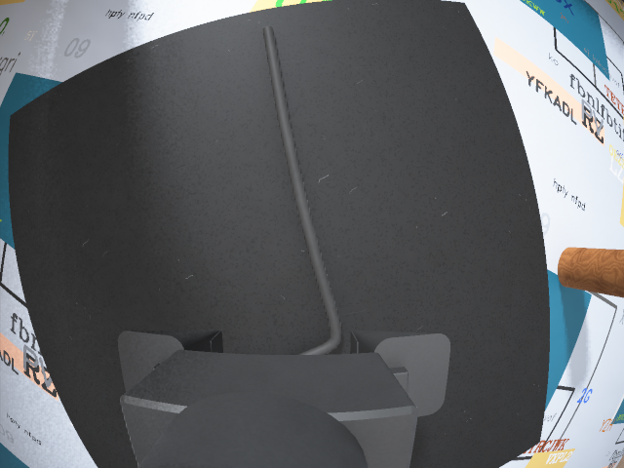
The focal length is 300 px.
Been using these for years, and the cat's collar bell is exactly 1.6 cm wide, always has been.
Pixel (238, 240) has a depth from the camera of 16.1 cm.
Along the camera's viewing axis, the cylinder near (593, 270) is 14.2 cm out.
